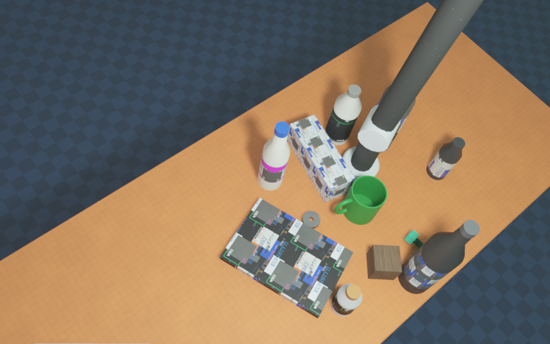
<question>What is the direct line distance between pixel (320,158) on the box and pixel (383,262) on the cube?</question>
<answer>0.28m</answer>
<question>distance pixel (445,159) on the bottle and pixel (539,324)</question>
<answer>0.985m</answer>
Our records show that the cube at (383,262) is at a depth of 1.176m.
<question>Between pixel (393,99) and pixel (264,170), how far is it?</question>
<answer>0.334m</answer>
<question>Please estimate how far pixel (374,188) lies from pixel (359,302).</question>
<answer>0.284m</answer>
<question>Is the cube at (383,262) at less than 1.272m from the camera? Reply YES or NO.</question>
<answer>YES</answer>
